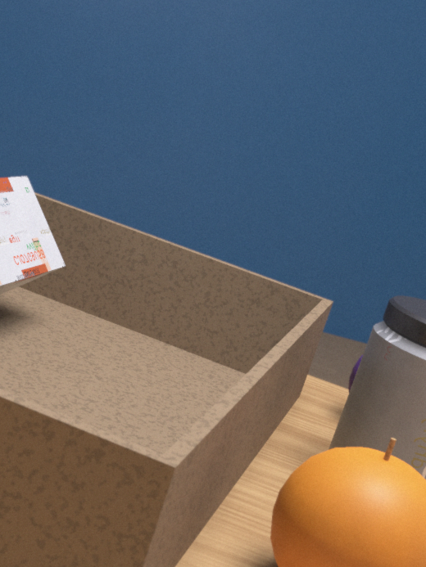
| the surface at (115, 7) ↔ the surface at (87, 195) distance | 64.2 centimeters |
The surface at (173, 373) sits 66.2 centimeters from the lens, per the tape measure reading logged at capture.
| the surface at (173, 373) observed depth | 66.2 centimeters |
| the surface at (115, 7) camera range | 327.4 centimeters |
